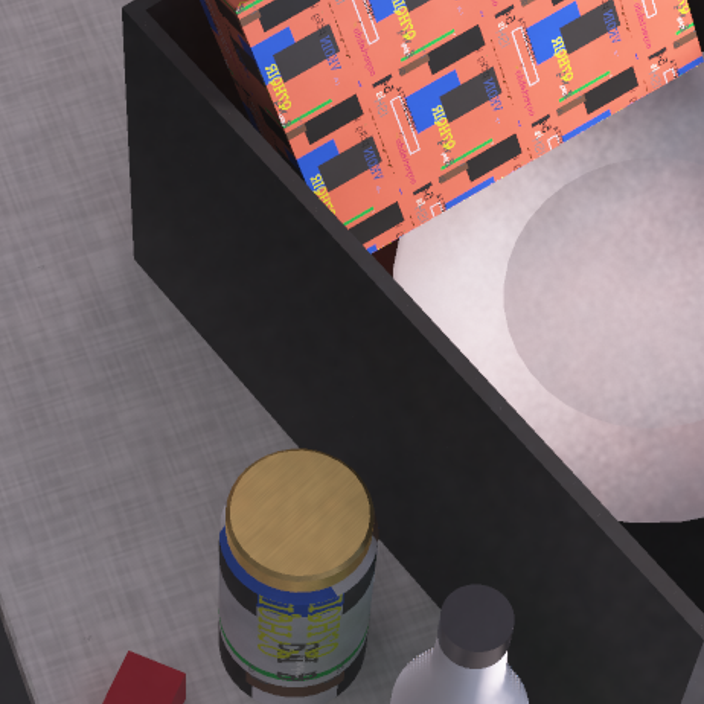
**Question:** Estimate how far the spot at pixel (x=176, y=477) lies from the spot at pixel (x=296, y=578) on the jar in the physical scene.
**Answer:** A string stretched from the spot at pixel (x=296, y=578) on the jar to the spot at pixel (x=176, y=477) would measure 0.2 metres.

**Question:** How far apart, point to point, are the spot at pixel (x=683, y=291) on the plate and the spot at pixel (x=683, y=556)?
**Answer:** From the spot at pixel (x=683, y=291) on the plate to the spot at pixel (x=683, y=556) it is 0.14 metres.

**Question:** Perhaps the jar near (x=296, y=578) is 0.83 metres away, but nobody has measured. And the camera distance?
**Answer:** Seen from the camera, the jar near (x=296, y=578) lies at a depth of 1.23 metres.

